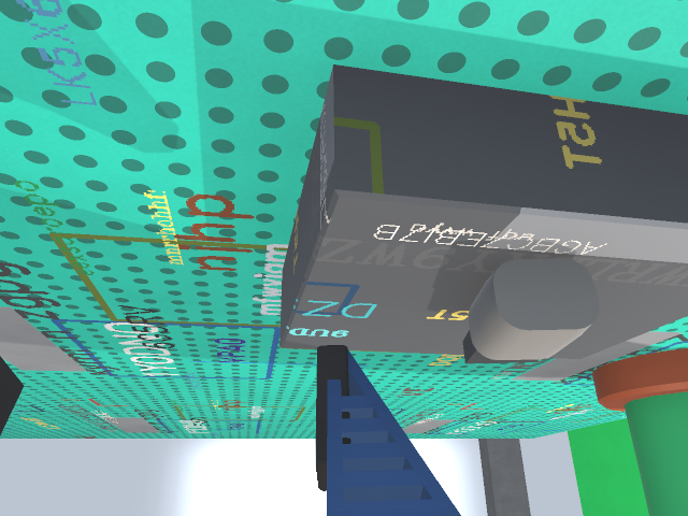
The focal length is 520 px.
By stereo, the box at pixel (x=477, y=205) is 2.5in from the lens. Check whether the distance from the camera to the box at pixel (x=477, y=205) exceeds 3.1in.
no

